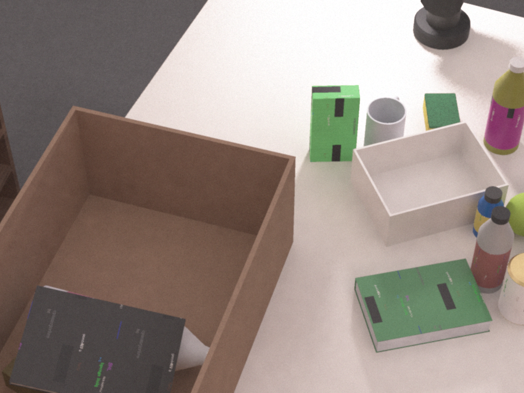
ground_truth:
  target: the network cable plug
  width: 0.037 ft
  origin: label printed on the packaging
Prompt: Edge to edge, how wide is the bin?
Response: About 0.8 ft across.

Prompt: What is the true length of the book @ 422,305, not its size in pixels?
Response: Maybe 0.7 ft.

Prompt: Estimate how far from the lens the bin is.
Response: 7.1 ft or so.

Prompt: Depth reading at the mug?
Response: Estimated at 7.3 ft.

